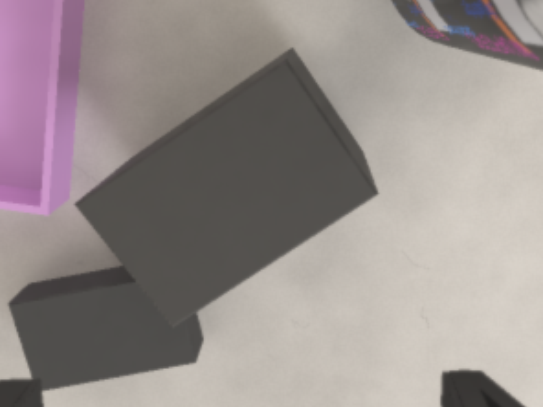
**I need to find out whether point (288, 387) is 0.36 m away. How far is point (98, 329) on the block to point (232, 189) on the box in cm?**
8.3 centimetres

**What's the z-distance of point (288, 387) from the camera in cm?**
24.1 centimetres

